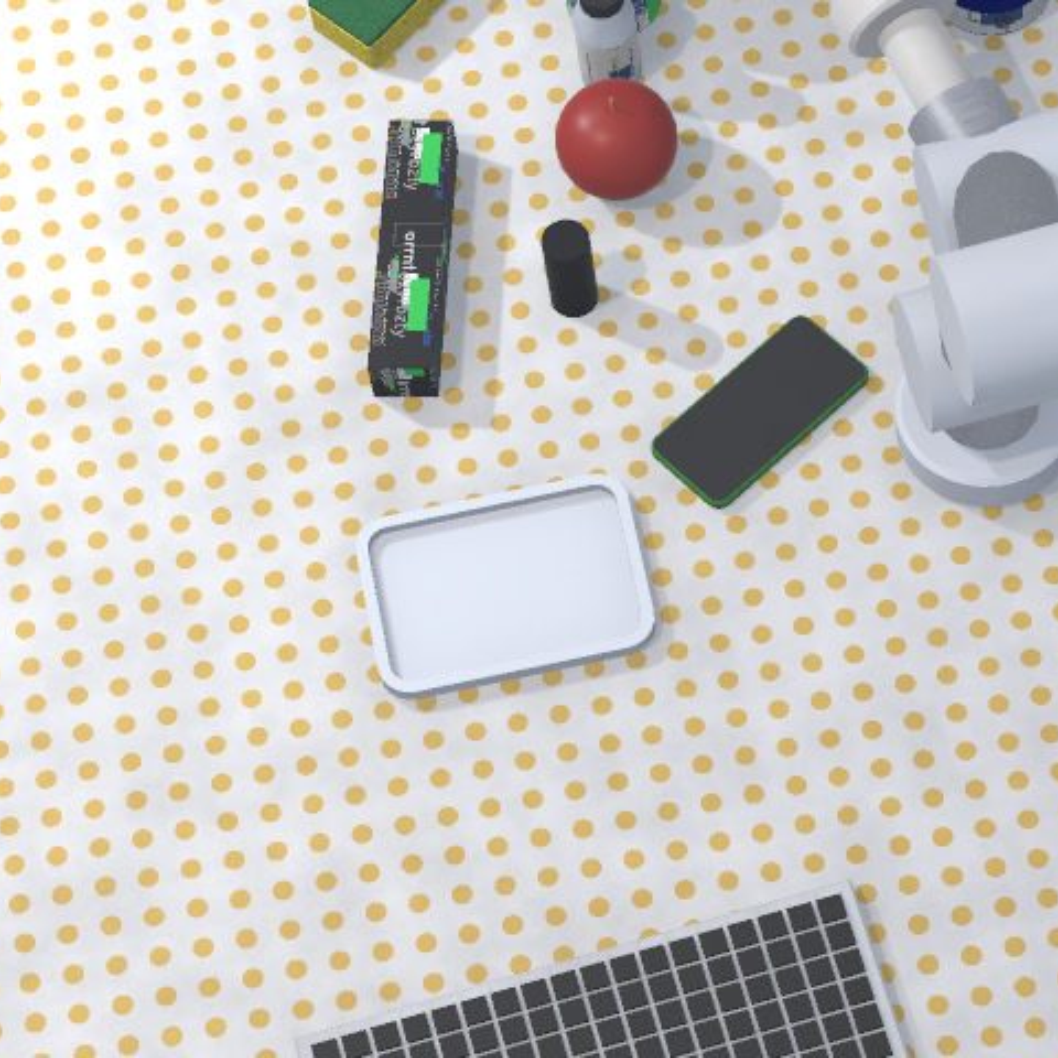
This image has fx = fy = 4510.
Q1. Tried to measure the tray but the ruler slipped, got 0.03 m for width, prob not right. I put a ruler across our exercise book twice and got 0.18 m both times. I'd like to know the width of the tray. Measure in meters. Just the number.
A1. 0.18

